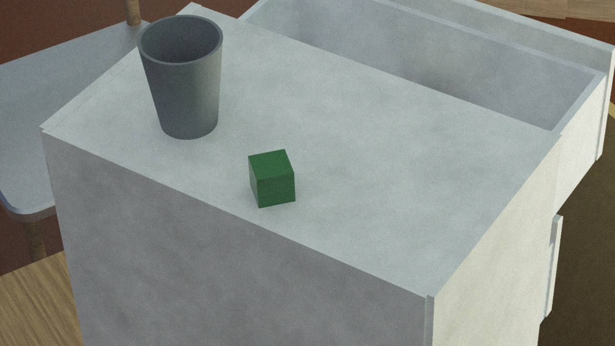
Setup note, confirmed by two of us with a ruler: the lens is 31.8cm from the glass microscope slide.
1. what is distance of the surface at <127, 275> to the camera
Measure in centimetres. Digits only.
128.1
